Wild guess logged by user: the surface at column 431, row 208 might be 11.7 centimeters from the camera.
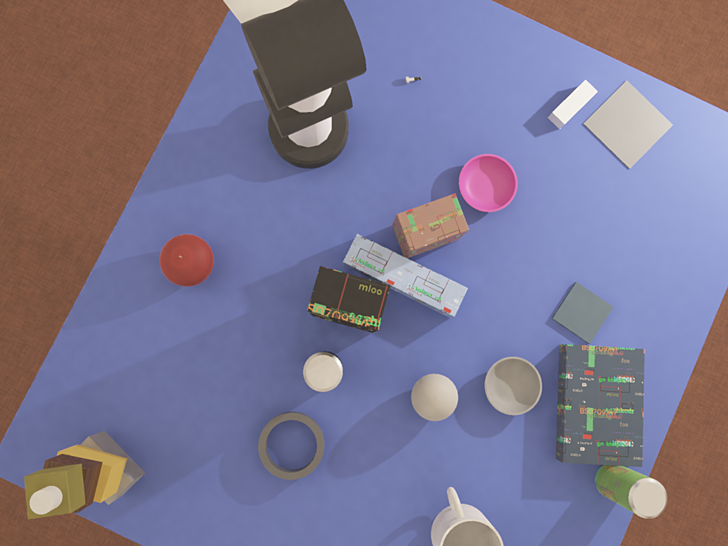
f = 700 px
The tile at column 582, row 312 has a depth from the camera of 109 centimeters.
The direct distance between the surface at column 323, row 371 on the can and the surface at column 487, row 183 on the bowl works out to 40.7 centimeters.
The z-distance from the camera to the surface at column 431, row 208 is 101 centimeters.
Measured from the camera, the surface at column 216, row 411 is 106.4 centimeters away.
